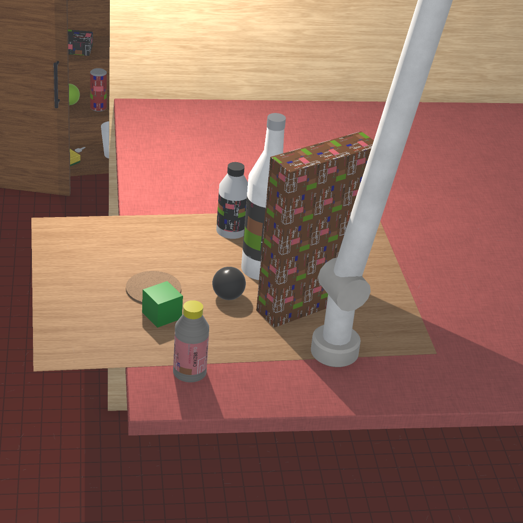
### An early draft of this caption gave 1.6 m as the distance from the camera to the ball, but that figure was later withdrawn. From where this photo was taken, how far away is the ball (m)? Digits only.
2.1

